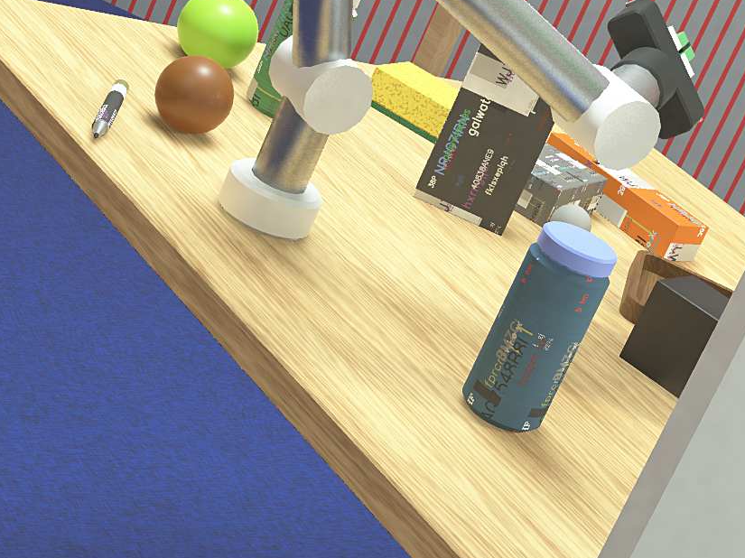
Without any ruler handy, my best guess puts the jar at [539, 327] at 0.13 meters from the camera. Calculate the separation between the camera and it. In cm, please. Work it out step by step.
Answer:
Physical size ≈ 15.2 cm
Endpoints: (492, 424), (586, 231)
Size in pixels = √((586 - 492)² + (424 - 231)²) = 215 px
Focal length ≈ 2090 px
Distance = focal length · physical size / size in pixels = 2090 · 15.2 / 215 = 147.8 cm
